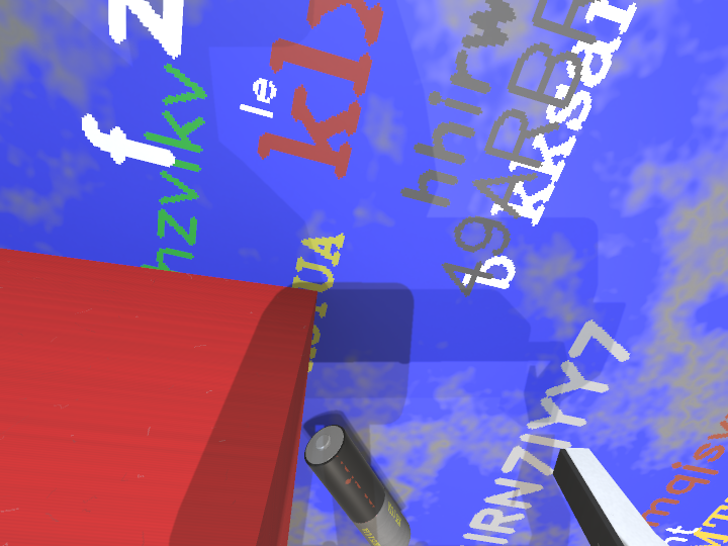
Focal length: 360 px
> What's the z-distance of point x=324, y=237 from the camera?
Point x=324, y=237 sits 9 centimeters from the camera.
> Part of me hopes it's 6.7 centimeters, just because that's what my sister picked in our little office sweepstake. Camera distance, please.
The z-distance from the camera to point x=324, y=237 is 9 centimeters.
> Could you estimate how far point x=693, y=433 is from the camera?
Point x=693, y=433 has a depth from the camera of 11.8 centimeters.
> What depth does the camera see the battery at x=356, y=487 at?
Seen from the camera, the battery at x=356, y=487 lies at a depth of 10.7 centimeters.
